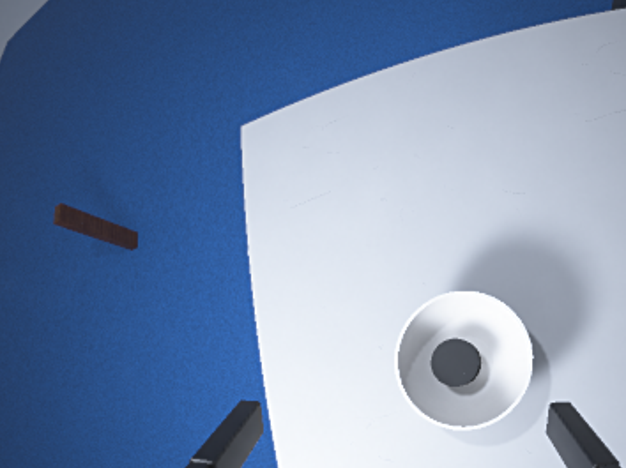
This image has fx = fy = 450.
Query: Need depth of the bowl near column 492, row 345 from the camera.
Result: About 40.4 centimetres.
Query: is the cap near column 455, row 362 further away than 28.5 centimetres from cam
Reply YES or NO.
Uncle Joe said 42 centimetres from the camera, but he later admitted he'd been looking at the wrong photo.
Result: YES.
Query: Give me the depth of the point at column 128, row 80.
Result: About 256.6 centimetres.
